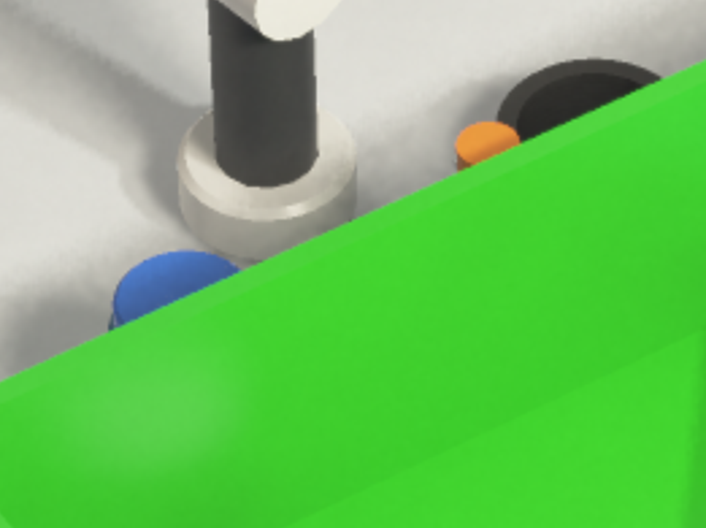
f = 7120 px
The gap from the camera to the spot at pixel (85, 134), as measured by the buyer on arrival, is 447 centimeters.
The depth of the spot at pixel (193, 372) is 409 centimeters.
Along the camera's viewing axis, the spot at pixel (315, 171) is 438 centimeters out.
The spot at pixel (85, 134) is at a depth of 447 centimeters.
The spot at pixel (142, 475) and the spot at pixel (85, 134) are 41 centimeters apart.
